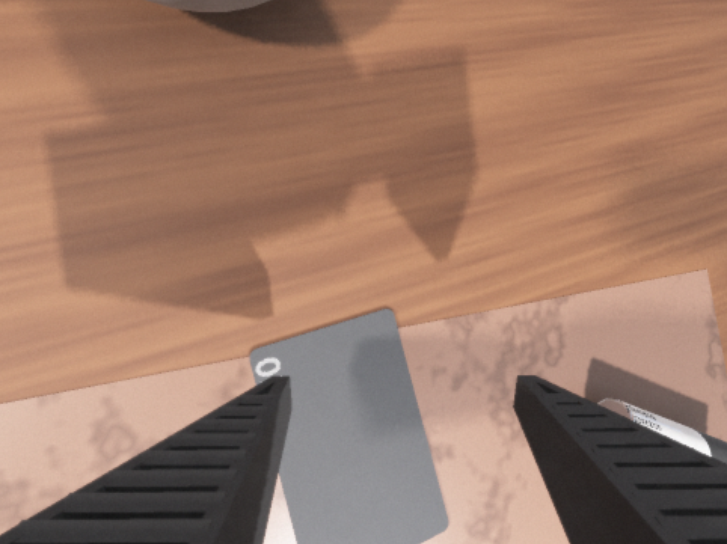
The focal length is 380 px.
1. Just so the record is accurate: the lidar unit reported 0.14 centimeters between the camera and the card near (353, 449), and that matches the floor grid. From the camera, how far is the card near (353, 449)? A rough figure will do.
It looks closer to 14 centimeters, so I'd double-check that 0.14 centimeters.
